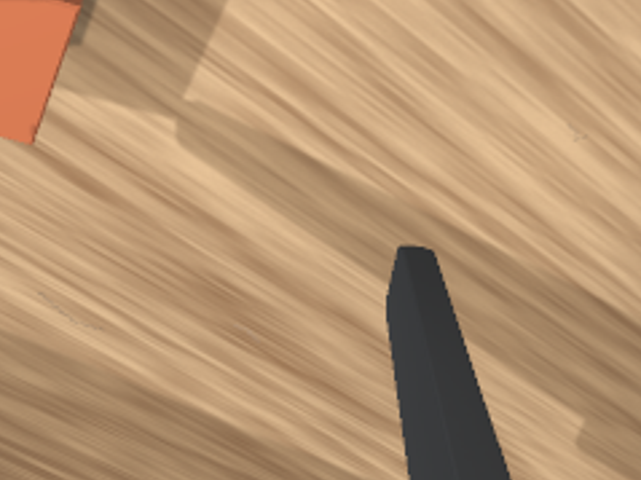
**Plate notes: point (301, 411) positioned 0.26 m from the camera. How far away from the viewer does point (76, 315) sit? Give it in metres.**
0.231

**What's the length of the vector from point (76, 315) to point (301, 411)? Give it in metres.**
0.058

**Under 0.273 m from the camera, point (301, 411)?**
Yes

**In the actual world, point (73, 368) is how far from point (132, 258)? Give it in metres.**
0.038

